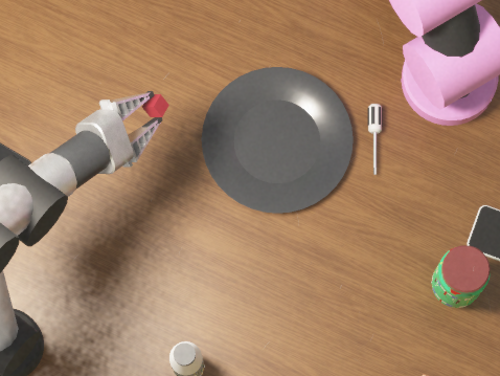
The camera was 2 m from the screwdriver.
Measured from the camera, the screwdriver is 2 m away.
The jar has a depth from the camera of 1.9 m.
